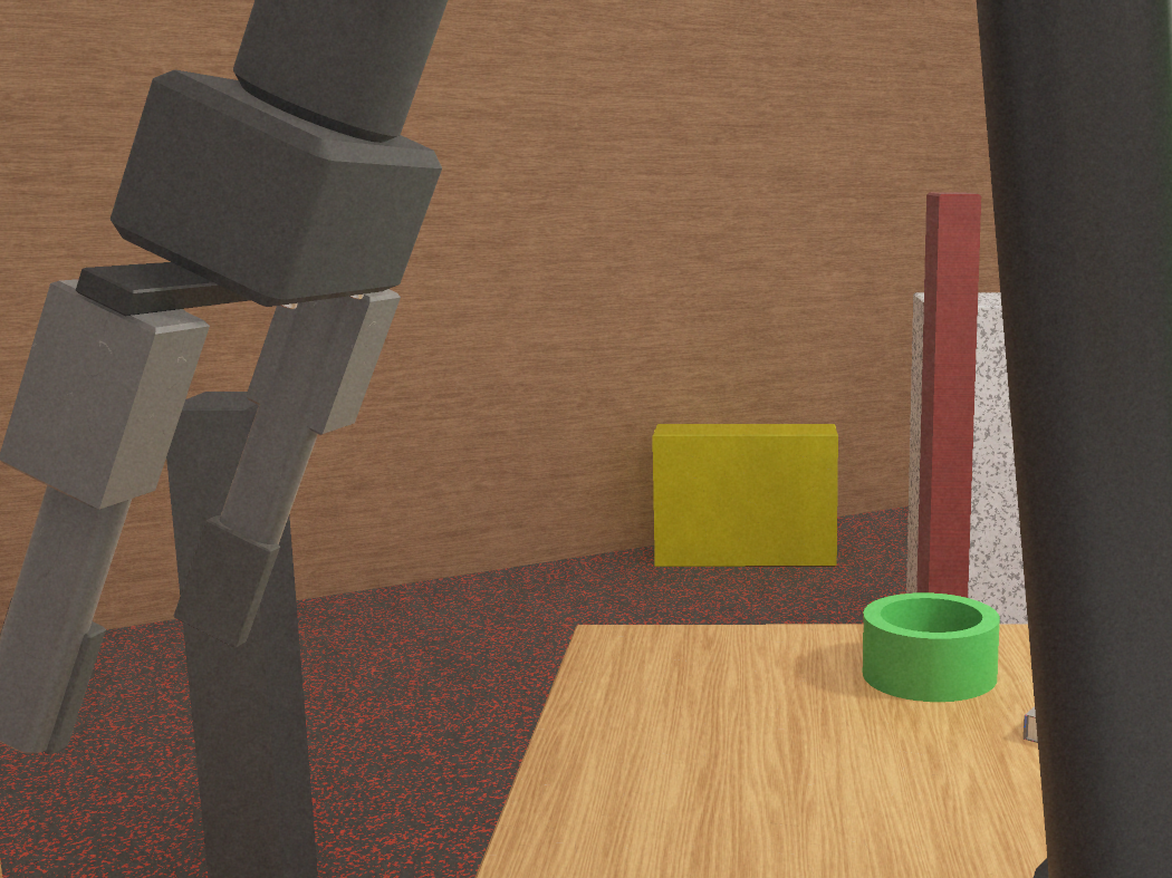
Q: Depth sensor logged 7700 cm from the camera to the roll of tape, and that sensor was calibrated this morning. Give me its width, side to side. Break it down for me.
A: 7700 cm can't be right, so I'll go by the picture.
Distance from the camera ≈ 93.6 cm
Endpoints: (863, 647), (998, 647)
Apparent span = 998 − 863 = 135 px
Focal length ≈ 1290 px
True span = distance from the camera × apparent span / focal length = 93.6 × 135 / 1290 = 9.8 cm
